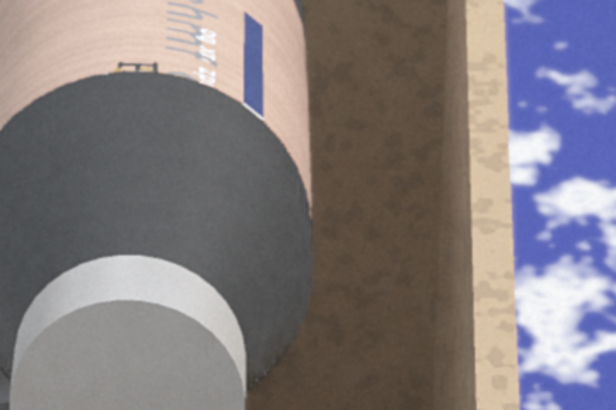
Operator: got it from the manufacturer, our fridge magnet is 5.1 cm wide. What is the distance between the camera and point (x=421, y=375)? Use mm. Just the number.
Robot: 728
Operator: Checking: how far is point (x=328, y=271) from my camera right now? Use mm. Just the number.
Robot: 714
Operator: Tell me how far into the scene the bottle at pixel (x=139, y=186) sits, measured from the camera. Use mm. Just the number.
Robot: 531
